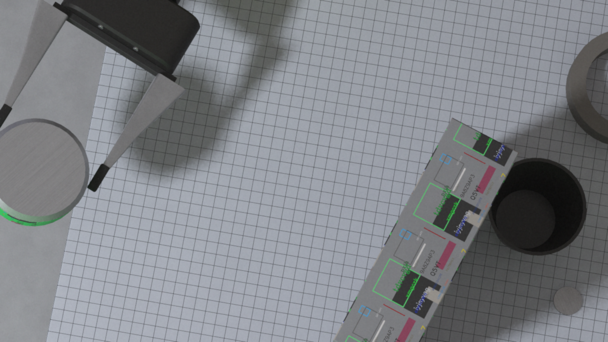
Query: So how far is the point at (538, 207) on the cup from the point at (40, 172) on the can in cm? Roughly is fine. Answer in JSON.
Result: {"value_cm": 45}
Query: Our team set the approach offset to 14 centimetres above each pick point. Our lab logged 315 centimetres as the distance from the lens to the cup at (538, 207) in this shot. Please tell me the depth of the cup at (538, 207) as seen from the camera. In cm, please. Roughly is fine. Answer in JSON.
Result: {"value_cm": 315}
